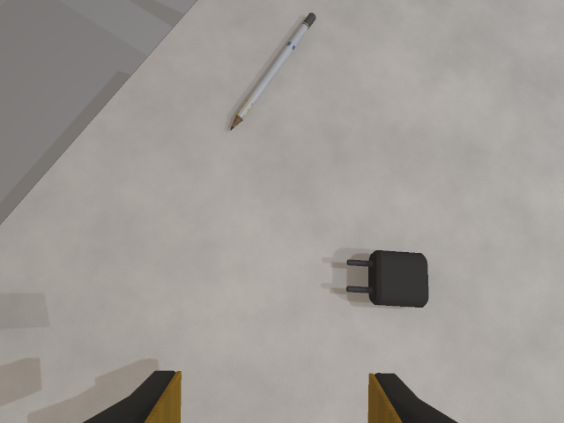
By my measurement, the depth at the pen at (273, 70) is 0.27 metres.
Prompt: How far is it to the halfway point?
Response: 0.135 metres

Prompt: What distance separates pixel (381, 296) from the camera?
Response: 0.222 metres

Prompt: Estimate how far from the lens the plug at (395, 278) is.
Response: 0.225 metres

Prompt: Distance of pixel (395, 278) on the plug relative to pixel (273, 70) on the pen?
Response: 0.176 metres

